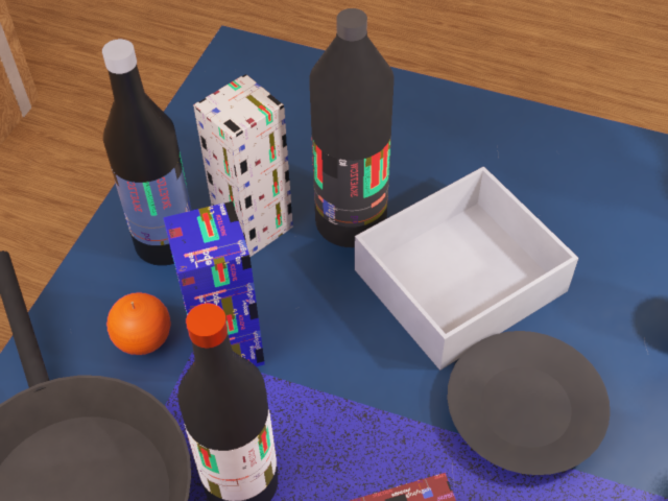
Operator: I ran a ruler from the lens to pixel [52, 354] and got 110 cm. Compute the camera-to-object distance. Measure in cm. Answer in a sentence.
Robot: It's 110 cm away.
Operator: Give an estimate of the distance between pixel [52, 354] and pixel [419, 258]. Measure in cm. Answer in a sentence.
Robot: It comes to 44.9 cm.
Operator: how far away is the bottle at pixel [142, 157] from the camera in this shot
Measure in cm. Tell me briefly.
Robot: 102 cm.
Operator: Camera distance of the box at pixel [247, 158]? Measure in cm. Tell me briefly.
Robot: Depth: 105.1 cm.
